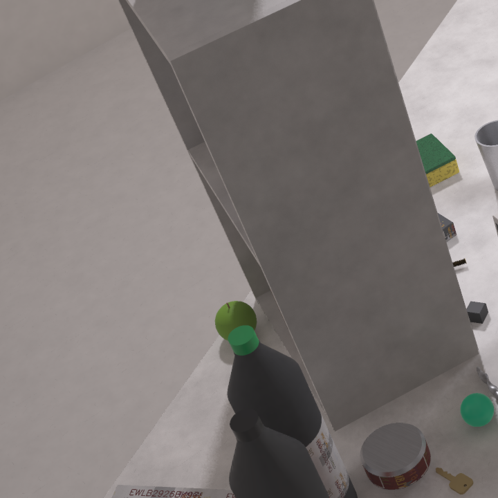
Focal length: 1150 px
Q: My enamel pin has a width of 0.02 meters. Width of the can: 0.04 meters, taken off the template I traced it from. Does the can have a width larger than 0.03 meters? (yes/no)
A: yes
